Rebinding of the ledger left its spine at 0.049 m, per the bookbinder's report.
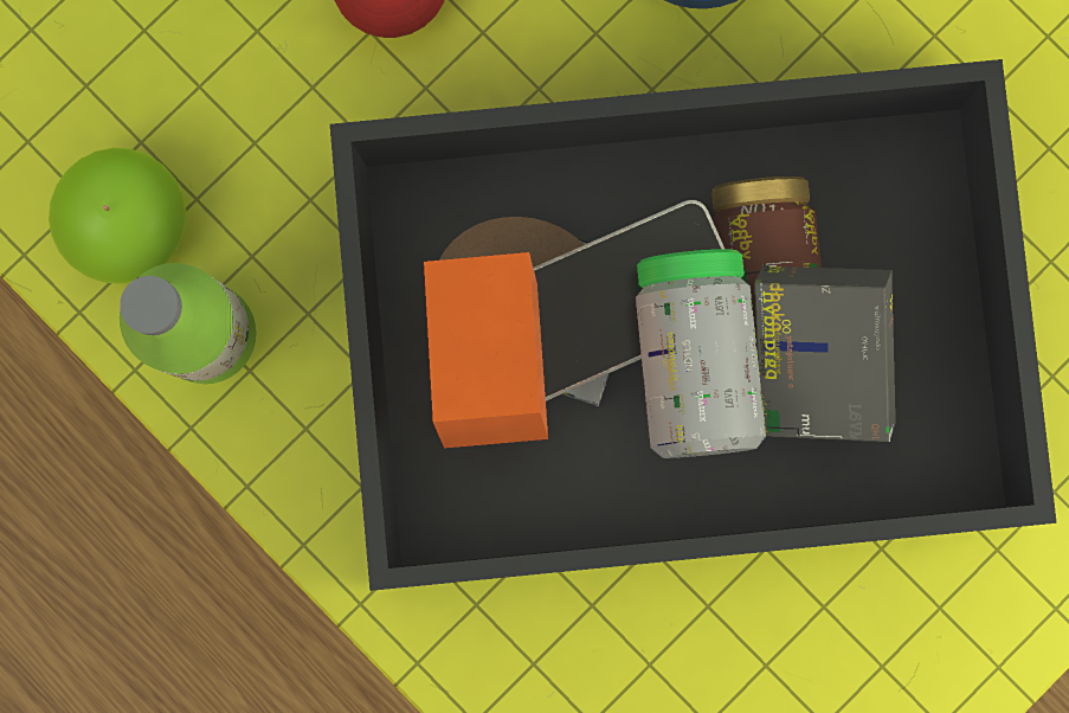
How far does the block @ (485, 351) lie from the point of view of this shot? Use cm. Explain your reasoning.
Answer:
Actual size ~ 10.4 cm
Edges: (478, 257), (491, 443)
Size in pixels = sqrt((491 - 478)**2 + (443 - 257)**2) = 186 px
Focal length ~ 2990 px
Distance from the camera = focal length * actual size / size in pixels = 2990 * 10.4 / 186 = 167.2 cm
